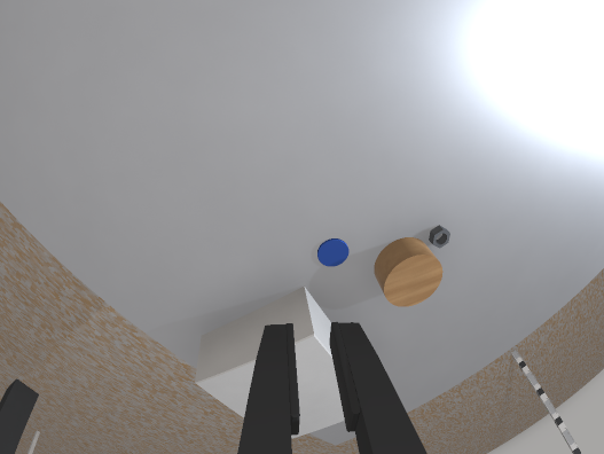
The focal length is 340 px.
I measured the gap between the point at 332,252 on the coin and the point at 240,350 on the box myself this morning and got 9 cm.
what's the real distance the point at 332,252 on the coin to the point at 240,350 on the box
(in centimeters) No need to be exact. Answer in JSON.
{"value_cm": 9}
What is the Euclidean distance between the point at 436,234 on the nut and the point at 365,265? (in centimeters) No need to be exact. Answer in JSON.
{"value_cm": 5}
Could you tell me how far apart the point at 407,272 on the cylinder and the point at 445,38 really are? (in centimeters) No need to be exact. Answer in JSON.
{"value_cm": 15}
